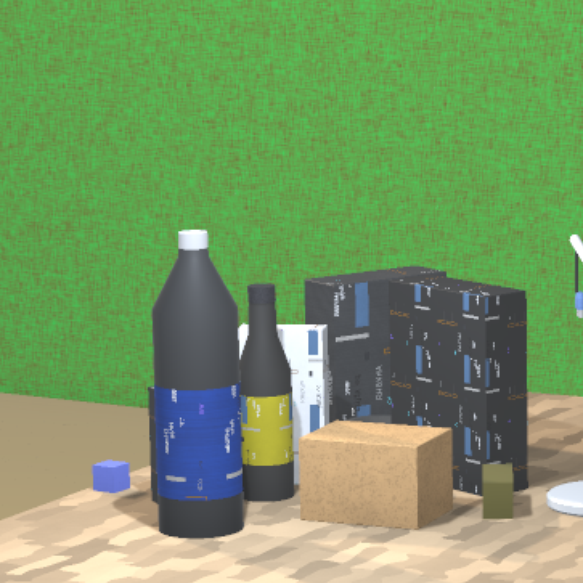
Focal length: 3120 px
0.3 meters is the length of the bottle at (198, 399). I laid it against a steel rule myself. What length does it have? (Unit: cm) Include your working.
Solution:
Physical size ≈ 30.0 cm (as stated)
Answer: 30.0 cm
